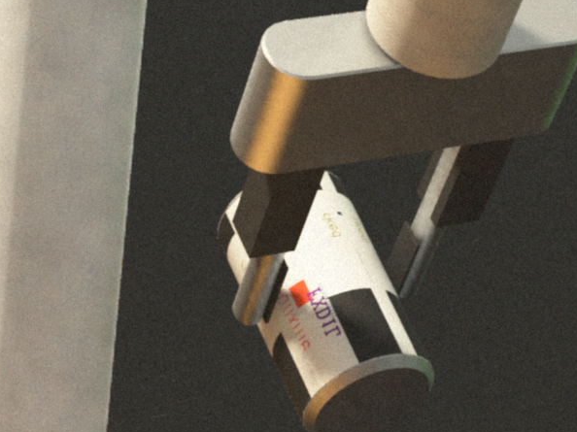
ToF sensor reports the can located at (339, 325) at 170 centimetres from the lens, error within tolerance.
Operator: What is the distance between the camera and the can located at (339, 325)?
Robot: 170 centimetres.
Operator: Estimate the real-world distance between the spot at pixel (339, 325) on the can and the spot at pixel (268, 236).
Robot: ~8.6 centimetres.
